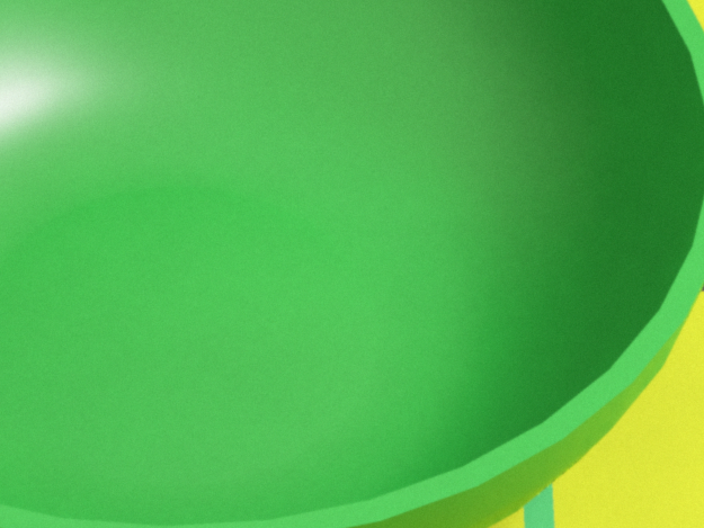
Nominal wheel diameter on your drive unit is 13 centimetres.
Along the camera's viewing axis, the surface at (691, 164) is 37.6 centimetres out.
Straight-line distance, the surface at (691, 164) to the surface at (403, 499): 6.8 centimetres.
